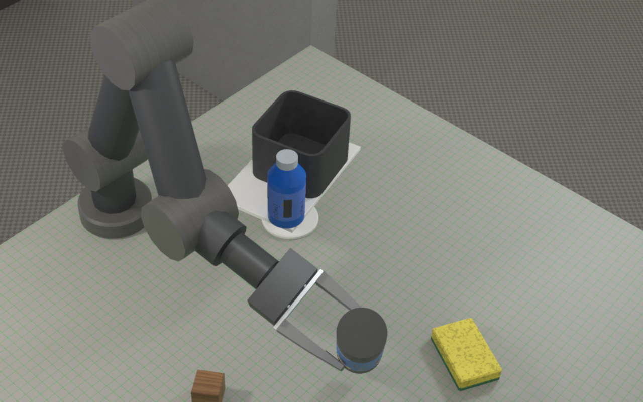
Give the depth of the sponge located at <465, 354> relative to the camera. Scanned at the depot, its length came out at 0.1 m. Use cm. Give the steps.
Actual span = 10.0 cm, as given
Endpoints: (449, 323), (482, 384)
Span in the image = √((482 − 449)² + (384 − 323)²) = 69 px
Focal length ≈ 1000 px
Distance from the camera = focal length × actual span / span in the image = 1000 × 10.0 / 69 = 144.9 cm
